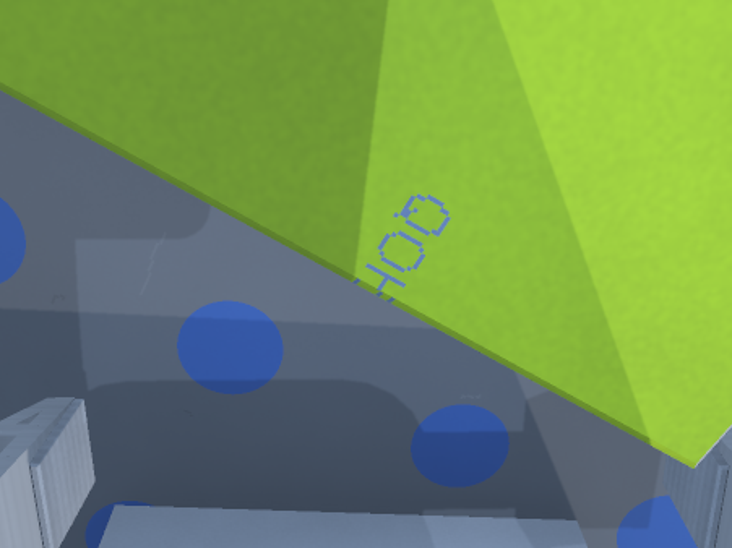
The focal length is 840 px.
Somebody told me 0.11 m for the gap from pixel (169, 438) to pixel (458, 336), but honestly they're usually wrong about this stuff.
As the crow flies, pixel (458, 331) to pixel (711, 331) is 0.02 m.
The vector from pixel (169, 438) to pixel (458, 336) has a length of 0.12 m.
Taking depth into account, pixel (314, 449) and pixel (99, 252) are 0.06 m apart.
